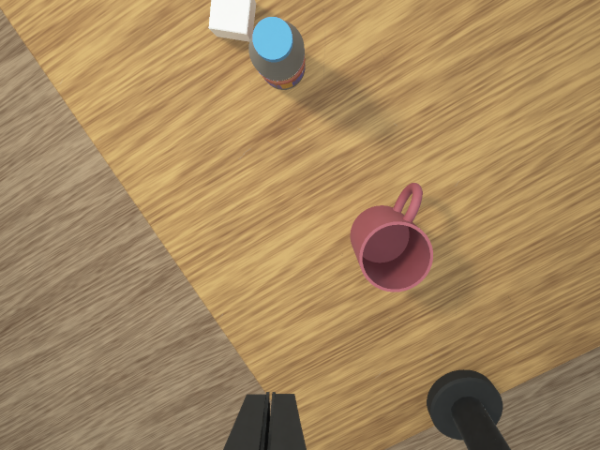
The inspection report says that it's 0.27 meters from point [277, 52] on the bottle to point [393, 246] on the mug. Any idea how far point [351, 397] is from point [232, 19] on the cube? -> 0.47 meters
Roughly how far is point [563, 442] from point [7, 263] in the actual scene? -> 2.13 meters
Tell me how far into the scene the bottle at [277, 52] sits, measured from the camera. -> 0.32 meters
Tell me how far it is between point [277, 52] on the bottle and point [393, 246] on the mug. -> 0.27 meters
